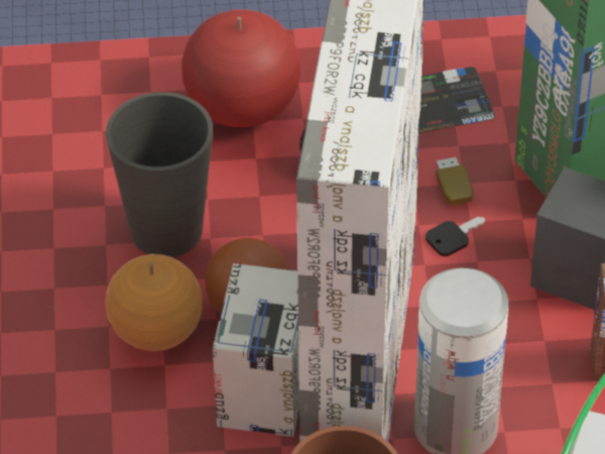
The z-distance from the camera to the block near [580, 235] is 1.61 metres.
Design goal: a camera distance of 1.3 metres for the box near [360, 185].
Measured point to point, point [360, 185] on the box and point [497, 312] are 0.18 metres apart.
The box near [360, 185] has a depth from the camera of 1.34 metres.
